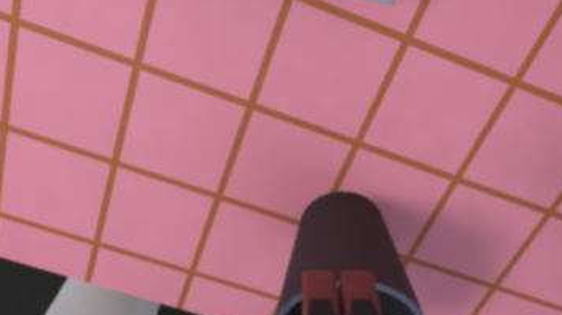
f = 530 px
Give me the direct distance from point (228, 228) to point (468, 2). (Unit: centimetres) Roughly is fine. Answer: roughly 17 centimetres
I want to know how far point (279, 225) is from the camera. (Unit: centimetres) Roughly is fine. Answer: roughly 31 centimetres
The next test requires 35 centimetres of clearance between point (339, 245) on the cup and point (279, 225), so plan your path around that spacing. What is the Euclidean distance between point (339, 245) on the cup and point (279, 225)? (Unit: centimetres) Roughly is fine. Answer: roughly 7 centimetres
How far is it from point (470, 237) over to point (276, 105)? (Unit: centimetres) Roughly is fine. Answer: roughly 14 centimetres
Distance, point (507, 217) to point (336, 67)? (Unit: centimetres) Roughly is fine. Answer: roughly 13 centimetres
